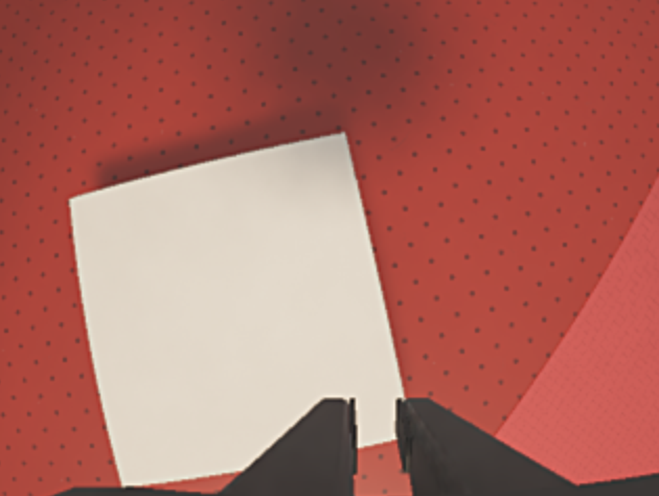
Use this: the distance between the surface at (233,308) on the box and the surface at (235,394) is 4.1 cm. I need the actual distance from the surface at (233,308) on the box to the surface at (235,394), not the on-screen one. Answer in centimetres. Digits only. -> 4.1
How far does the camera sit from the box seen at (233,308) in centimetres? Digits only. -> 24.6
